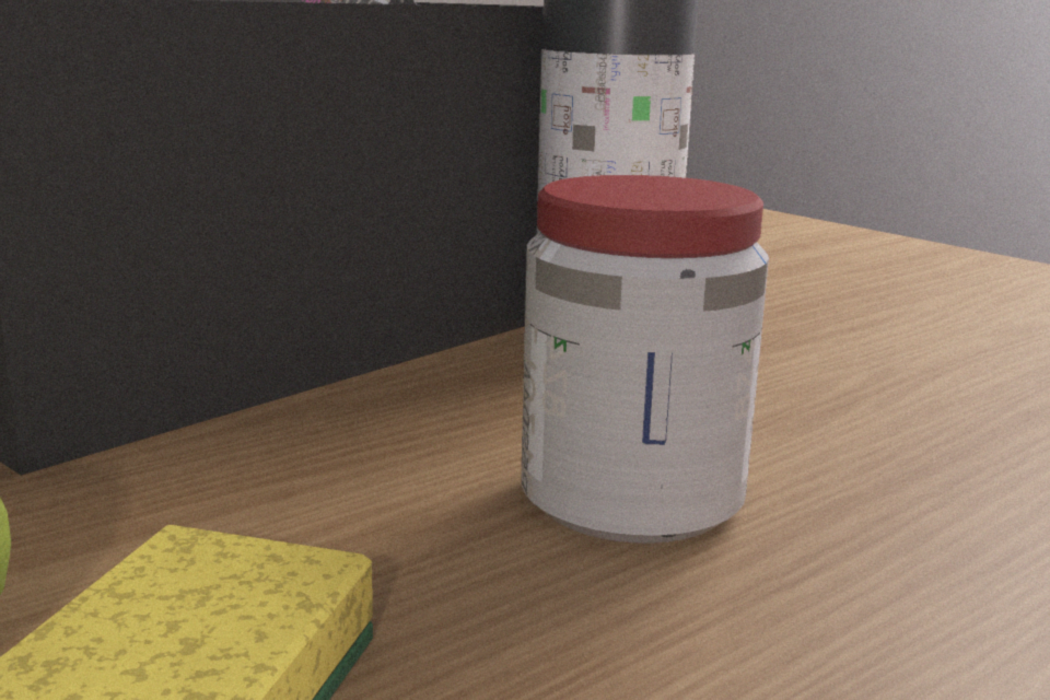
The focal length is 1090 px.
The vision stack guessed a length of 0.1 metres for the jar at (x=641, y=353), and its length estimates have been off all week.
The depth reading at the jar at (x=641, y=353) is 0.34 metres.
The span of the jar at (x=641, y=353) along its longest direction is 0.13 metres.
